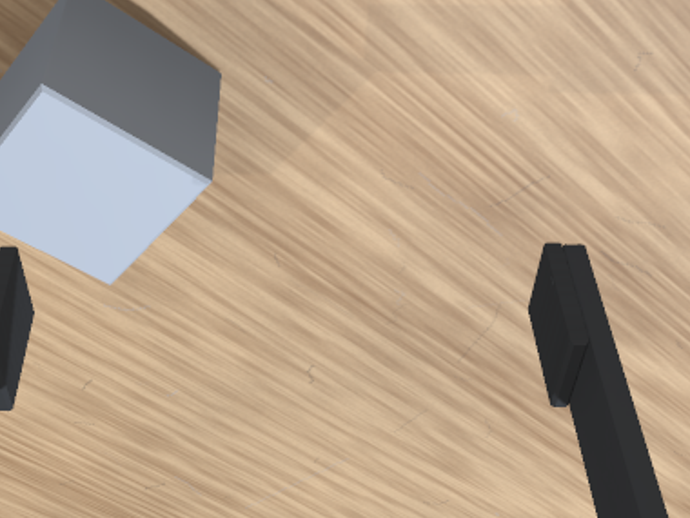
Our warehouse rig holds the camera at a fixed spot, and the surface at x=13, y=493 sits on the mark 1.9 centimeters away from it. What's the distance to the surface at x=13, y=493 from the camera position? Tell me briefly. I think there's been a mix-up: it looks like 28.6 centimeters, not 1.9 centimeters.
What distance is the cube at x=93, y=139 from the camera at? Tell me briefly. It's about 15.7 centimeters away.
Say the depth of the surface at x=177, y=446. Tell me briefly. That's 27.2 centimeters.
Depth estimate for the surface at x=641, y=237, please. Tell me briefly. Roughly 22.2 centimeters from the viewpoint.
